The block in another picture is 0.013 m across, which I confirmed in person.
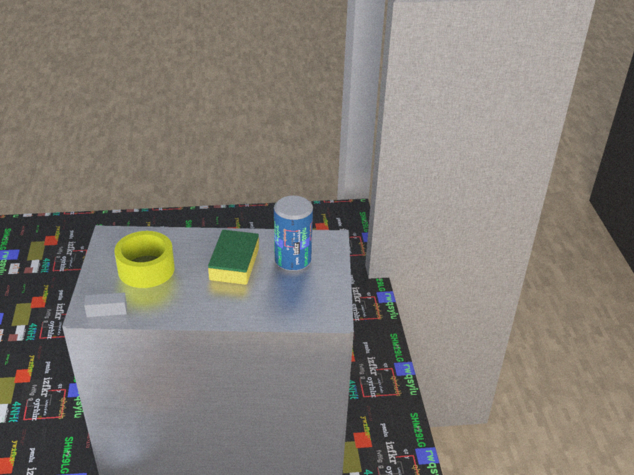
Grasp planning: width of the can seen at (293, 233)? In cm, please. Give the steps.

Depth ≈ 141.5 cm
Edges: (274, 233), (312, 233)
Span in the image = 312 - 274 = 38 px
Focal length ≈ 830 px
Actual span = depth × span in the image / focal length = 141.5 × 38 / 830 = 6.5 cm
